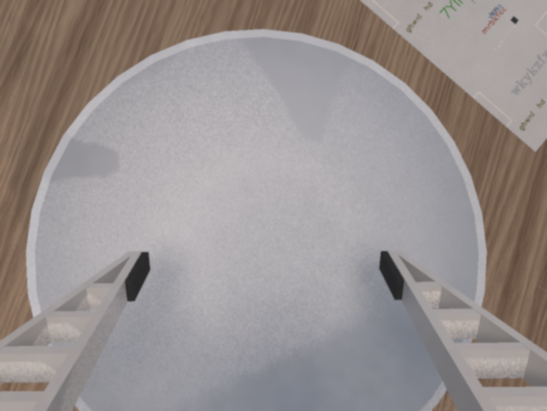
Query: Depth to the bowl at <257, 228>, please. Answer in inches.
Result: about 7.8 in
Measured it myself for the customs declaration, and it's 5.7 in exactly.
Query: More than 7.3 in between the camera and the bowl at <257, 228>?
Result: nope
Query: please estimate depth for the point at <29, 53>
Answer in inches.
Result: about 5.8 in
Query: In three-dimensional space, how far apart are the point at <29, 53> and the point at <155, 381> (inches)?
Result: about 4.4 in
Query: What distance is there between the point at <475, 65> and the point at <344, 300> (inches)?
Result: about 3.7 in
